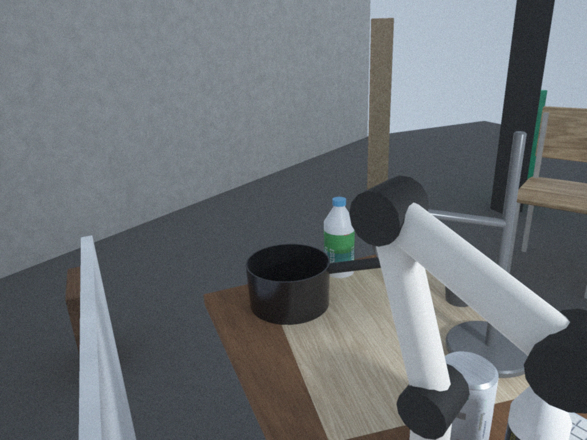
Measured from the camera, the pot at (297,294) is 88.4 centimeters away.
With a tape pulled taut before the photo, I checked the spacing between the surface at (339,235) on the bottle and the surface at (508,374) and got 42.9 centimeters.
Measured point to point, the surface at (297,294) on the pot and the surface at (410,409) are 40.4 centimeters apart.
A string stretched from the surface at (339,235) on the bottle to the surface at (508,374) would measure 42.9 centimeters.
